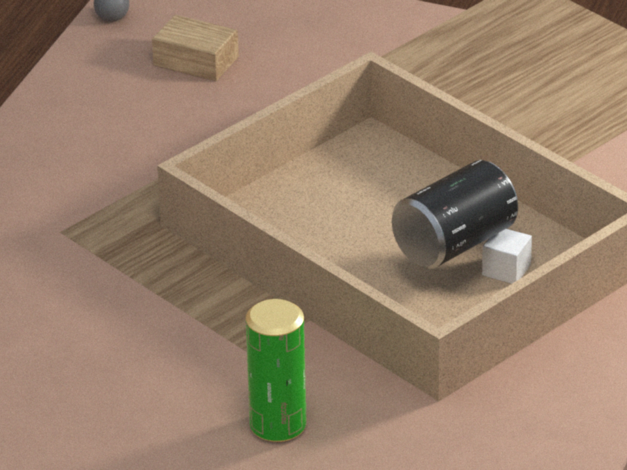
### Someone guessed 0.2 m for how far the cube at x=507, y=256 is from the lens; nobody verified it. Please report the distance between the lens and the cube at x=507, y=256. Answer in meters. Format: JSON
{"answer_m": 3.2}

